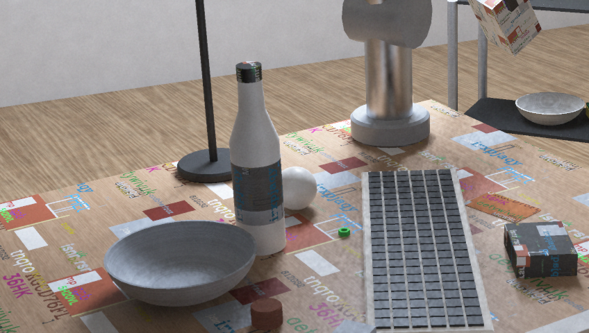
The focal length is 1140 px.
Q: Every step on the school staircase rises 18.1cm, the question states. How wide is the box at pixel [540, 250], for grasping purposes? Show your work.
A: Distance ≈ 129.8 cm
Edge pixels: (506, 251), (574, 248)
Size in pixels = √((574 − 506)² + (251 − 248)²) = 68 px
True size = distance × size in pixels ÷ focal length = 129.8 × 68 ÷ 1140 = 7.7 cm
